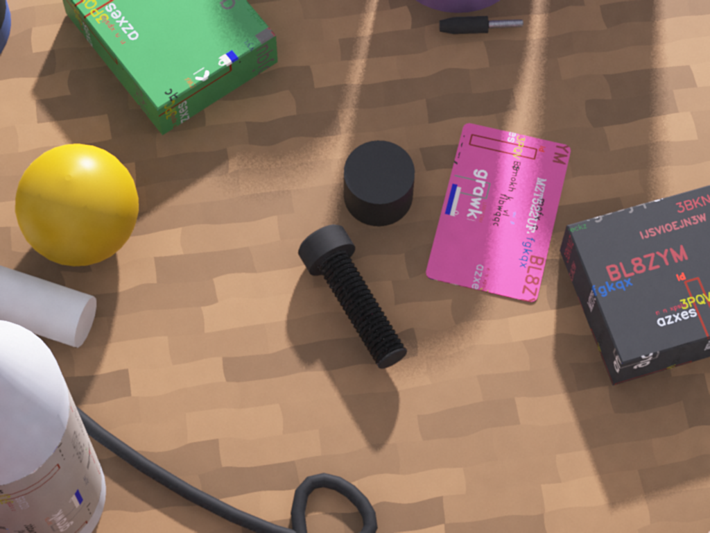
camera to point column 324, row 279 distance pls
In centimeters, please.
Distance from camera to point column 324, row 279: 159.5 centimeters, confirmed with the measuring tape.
159.5 cm.
